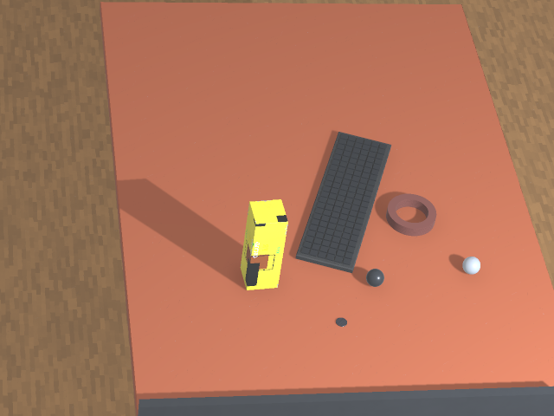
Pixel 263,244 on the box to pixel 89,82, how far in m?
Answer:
around 1.71 m
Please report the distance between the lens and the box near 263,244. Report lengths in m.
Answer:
around 3.66 m
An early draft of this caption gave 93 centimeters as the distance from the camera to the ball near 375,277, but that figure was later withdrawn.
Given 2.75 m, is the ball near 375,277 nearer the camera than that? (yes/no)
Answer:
no
